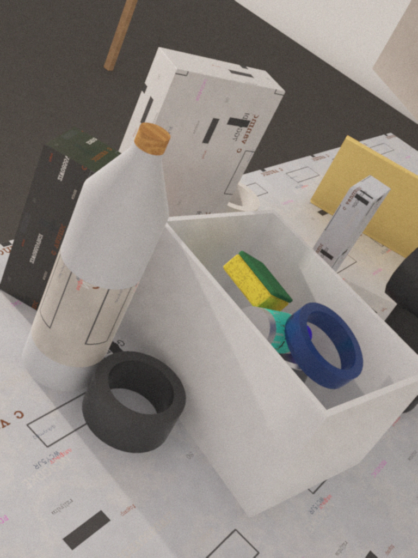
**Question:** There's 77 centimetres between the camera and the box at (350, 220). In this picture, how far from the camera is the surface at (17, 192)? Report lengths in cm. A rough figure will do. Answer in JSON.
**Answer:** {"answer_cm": 180}

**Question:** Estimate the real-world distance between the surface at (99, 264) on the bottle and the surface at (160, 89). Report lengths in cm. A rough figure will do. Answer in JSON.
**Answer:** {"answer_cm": 24}

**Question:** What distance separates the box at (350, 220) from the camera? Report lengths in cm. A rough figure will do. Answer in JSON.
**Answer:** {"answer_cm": 77}

